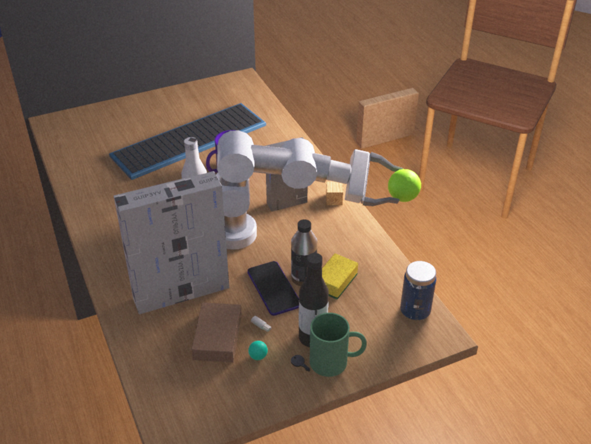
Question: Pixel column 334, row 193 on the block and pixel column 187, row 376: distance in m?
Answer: 0.63 metres

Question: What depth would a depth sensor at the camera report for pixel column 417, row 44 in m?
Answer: 4.45 metres

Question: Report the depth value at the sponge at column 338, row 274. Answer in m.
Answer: 1.76 metres

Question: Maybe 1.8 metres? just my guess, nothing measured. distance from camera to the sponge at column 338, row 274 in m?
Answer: 1.76 metres

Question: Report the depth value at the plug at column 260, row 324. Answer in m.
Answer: 1.68 metres

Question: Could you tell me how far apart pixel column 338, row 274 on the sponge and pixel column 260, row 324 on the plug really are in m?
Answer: 0.21 metres

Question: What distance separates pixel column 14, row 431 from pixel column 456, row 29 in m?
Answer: 3.3 metres

